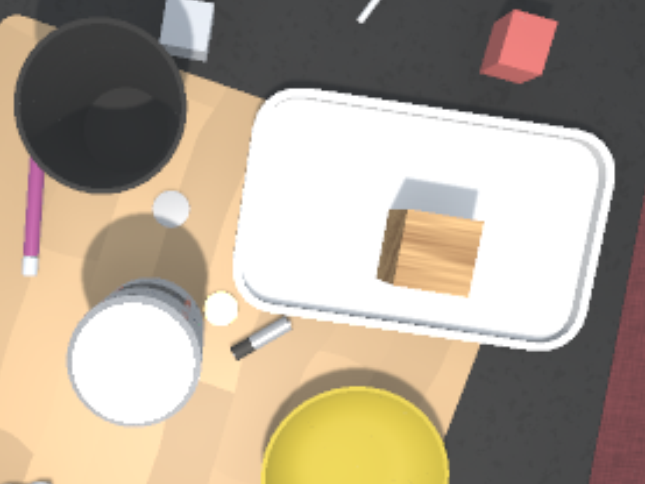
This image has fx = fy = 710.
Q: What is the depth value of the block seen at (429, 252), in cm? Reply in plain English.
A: Estimated at 45.4 centimetres.
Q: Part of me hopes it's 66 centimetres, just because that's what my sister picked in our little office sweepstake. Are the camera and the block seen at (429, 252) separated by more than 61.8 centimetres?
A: no
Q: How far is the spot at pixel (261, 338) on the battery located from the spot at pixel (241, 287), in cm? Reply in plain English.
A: Around 3.8 centimetres, point to point.
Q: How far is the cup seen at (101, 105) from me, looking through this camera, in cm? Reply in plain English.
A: I'd say 46.5 centimetres.
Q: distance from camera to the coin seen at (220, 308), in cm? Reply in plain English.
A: The coin seen at (220, 308) sits about 48.5 centimetres away.
